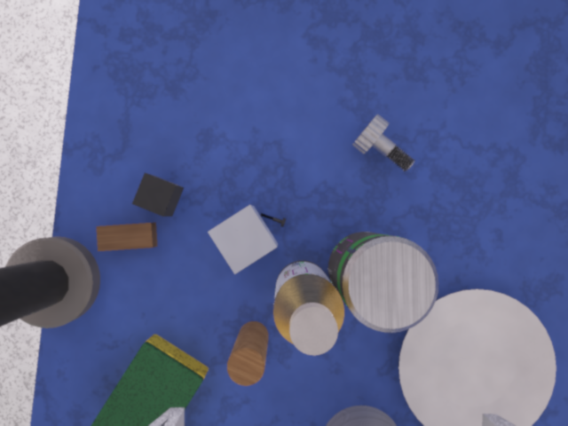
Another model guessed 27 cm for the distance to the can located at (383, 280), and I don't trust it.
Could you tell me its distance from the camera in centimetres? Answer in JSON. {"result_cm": 30.8}
